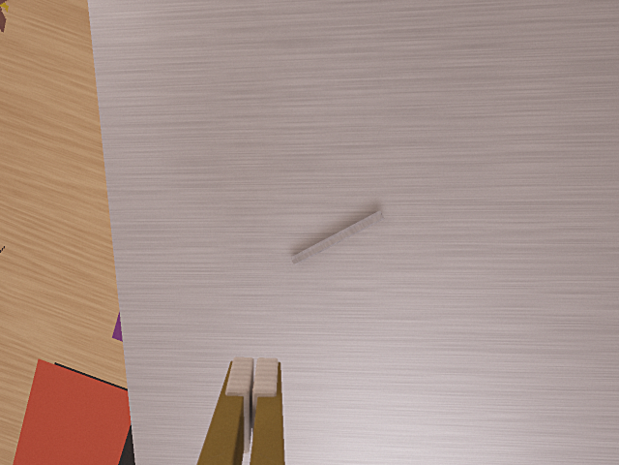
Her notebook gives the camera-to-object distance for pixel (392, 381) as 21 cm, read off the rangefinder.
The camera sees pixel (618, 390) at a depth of 21 cm.
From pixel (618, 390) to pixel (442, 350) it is 7 cm.
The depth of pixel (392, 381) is 21 cm.
